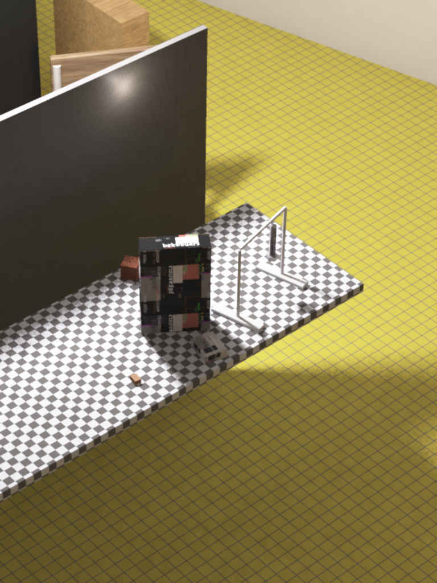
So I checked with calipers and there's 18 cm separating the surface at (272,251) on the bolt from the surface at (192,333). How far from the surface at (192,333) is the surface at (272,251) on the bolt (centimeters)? 18 cm.
